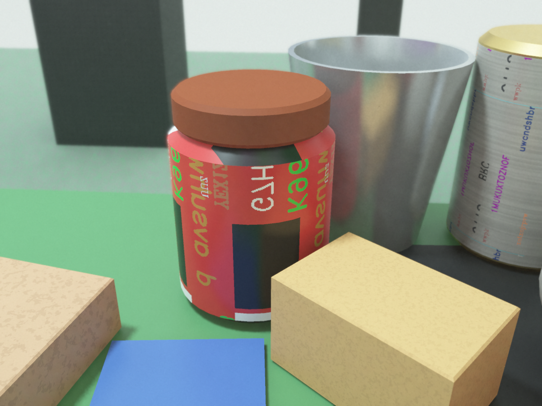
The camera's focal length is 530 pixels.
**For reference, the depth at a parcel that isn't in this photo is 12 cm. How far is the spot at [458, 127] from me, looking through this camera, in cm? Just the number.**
281

